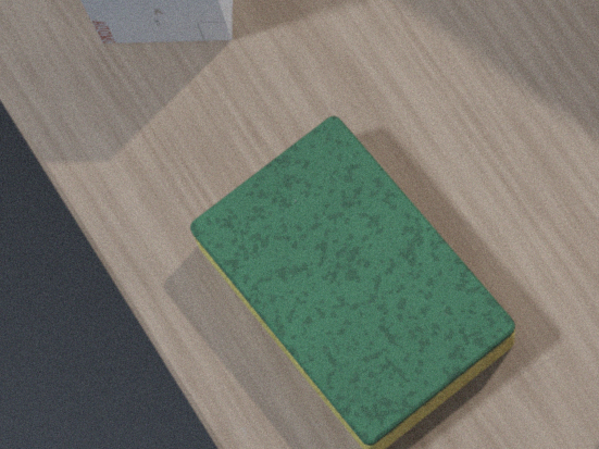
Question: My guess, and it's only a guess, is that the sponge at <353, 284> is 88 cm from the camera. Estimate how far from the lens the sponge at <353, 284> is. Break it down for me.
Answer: True size ≈ 11.6 cm
Opposite edges: (261, 168), (448, 397)
Apparent size = √((448 − 261)² + (397 − 168)²) = 296 px
Focal length ≈ 1930 px
Depth = focal length × true size ÷ apparent size = 1930 × 11.6 ÷ 296 = 75.6 cm
